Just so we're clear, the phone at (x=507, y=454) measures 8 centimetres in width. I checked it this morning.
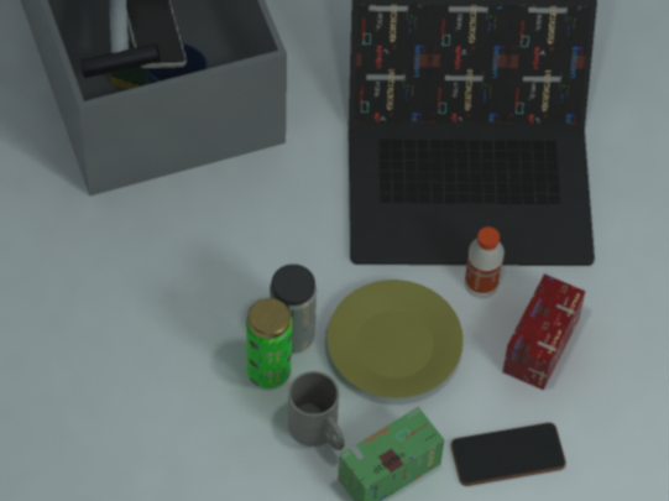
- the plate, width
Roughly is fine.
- 21 centimetres
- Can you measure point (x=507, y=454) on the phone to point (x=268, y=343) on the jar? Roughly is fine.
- It comes to 41 centimetres.
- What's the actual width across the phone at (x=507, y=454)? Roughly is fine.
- 8 centimetres wide.
